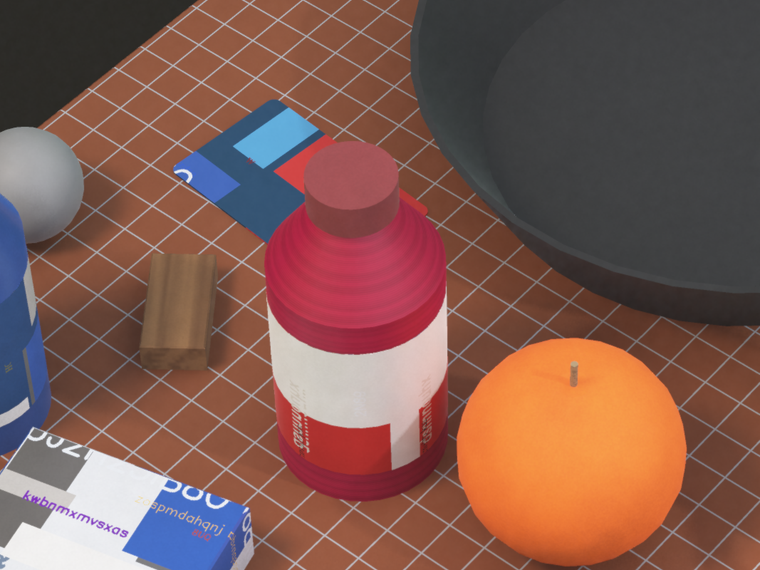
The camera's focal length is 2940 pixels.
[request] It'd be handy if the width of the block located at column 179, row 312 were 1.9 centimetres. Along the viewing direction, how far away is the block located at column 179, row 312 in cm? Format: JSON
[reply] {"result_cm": 104.8}
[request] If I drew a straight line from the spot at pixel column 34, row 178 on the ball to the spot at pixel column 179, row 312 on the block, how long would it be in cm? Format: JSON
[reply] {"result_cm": 7.2}
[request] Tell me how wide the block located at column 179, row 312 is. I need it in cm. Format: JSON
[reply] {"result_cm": 2.5}
